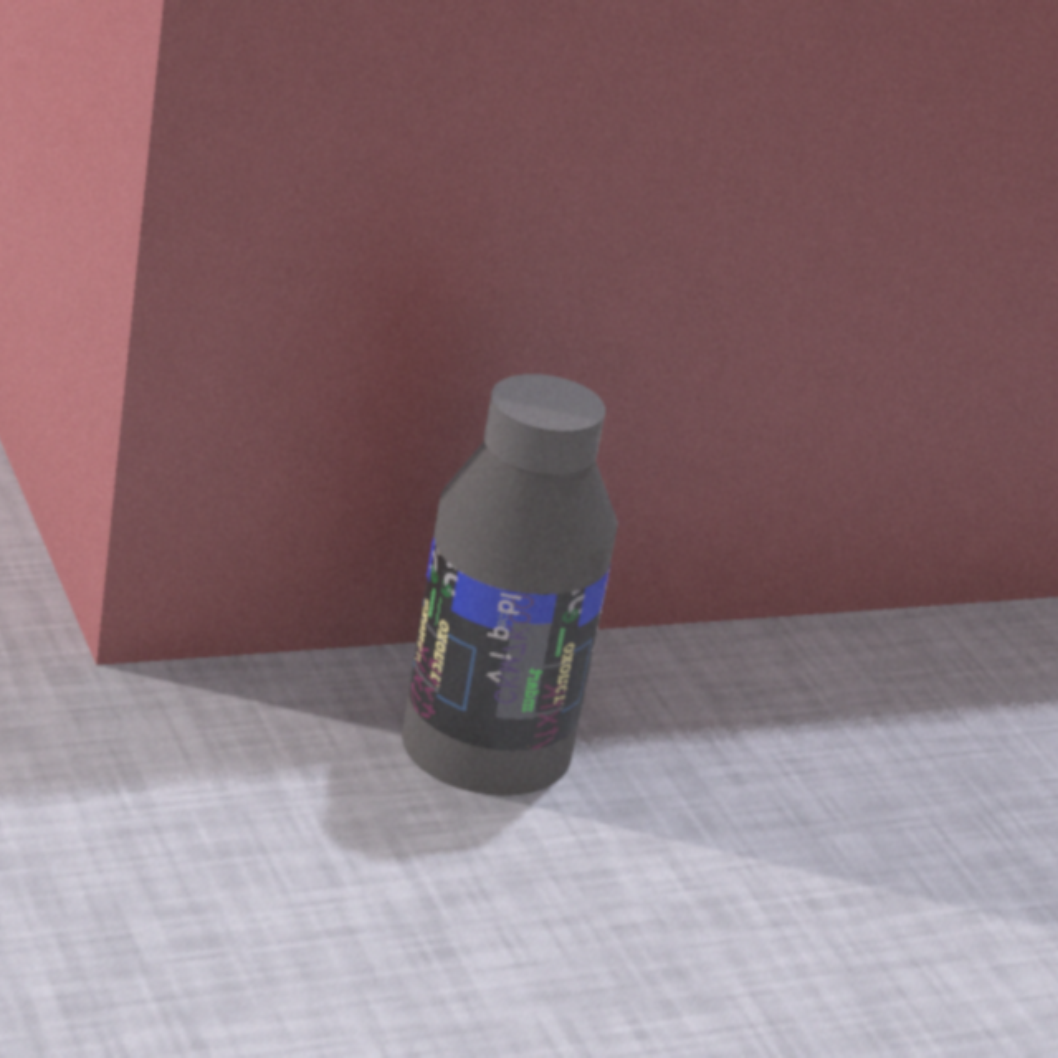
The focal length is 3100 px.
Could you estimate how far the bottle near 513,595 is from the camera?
80.9 cm
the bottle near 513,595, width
4.6 cm
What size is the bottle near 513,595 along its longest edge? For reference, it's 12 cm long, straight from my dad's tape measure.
12 cm
